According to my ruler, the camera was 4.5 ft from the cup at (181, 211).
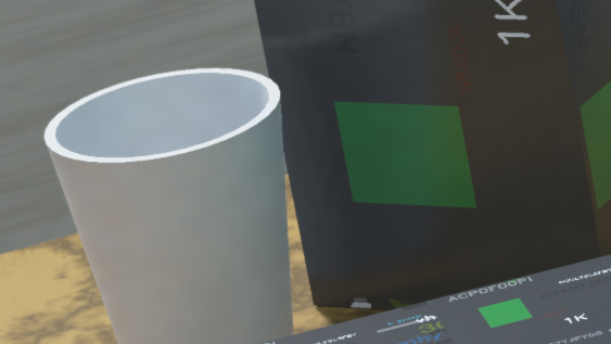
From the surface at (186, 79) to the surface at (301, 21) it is 0.1 ft.
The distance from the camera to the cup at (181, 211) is 4.5 ft.
